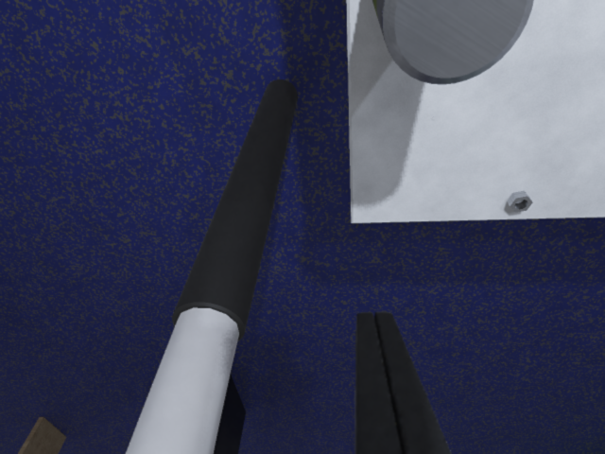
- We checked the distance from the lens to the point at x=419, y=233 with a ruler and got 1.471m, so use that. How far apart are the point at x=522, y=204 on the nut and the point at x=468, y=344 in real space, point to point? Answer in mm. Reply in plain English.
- I get 1730 millimetres.
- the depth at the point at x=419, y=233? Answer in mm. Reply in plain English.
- 1471 millimetres, as you mentioned.
